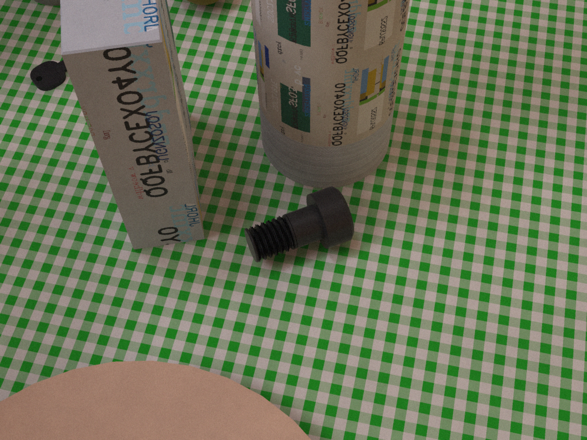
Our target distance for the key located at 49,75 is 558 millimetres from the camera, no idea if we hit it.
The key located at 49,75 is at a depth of 511 millimetres.
